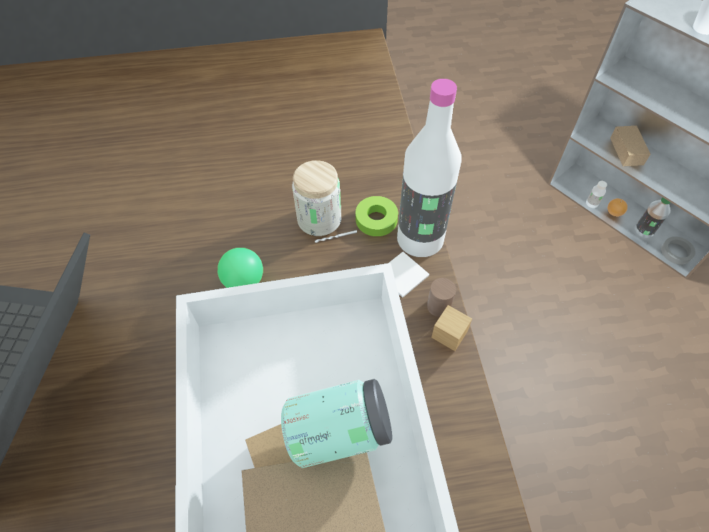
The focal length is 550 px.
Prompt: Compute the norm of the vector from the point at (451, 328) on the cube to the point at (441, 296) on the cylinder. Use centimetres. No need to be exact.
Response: Approximately 5 cm

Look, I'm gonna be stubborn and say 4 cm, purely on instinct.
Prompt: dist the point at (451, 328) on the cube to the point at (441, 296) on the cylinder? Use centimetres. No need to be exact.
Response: Approximately 5 cm

